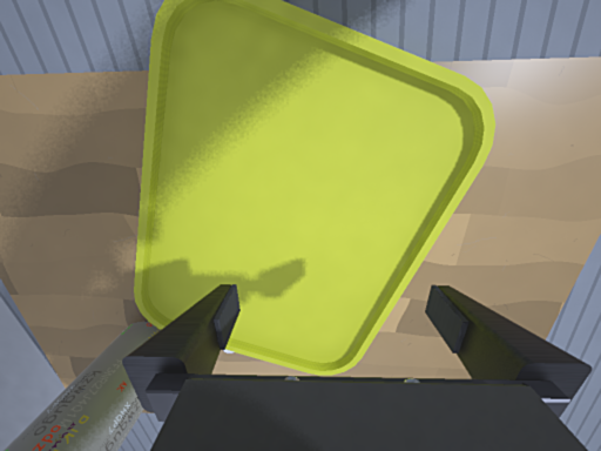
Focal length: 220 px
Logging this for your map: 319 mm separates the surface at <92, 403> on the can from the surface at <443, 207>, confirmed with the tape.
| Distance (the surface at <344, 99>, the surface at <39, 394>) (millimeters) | 2294 |
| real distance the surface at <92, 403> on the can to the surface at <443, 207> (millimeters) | 319 |
